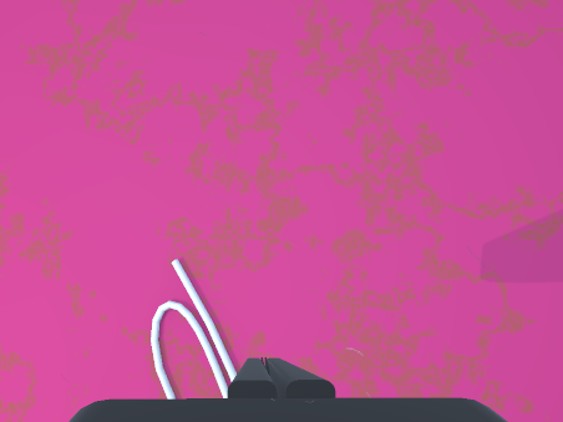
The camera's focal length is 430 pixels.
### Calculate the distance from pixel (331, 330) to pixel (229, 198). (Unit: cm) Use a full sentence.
In the real scene, pixel (331, 330) and pixel (229, 198) are separated by 9.4 centimeters, point to point.

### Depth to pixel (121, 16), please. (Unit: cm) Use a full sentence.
Measured from the camera, pixel (121, 16) is 27.9 centimeters away.

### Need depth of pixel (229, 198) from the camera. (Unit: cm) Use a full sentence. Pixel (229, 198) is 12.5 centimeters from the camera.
Relative to the camera, pixel (229, 198) sits at a depth of 12.5 centimeters.

